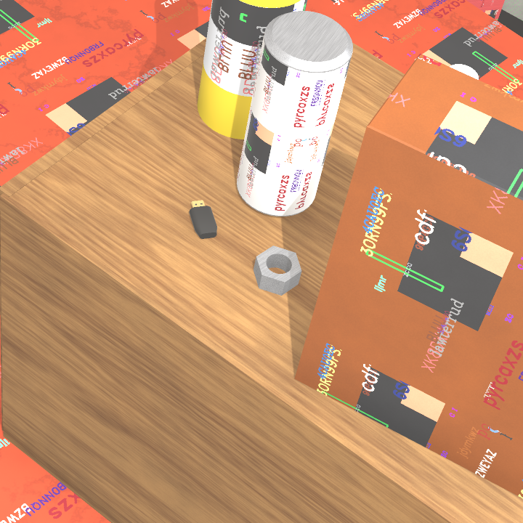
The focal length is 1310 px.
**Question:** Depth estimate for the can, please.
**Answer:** Approx. 775 millimetres.

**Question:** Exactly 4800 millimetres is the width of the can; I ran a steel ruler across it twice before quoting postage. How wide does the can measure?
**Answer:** 4800 millimetres can't be right. It looks like about 52 millimetres.

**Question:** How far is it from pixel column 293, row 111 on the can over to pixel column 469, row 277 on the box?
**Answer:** Approx. 183 millimetres.

